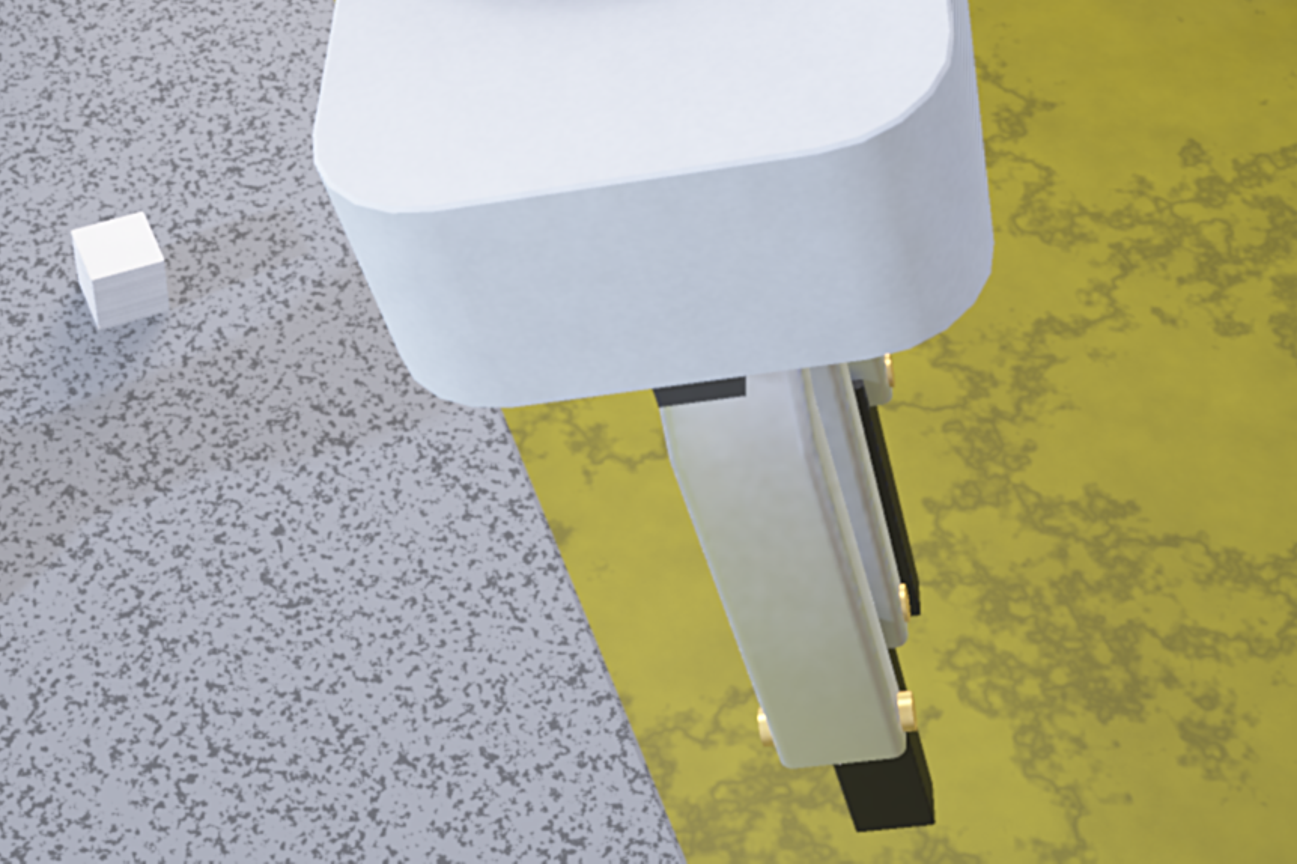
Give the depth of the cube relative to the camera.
76.6 centimeters.

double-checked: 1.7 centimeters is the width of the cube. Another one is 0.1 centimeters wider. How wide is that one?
1.8 centimeters.

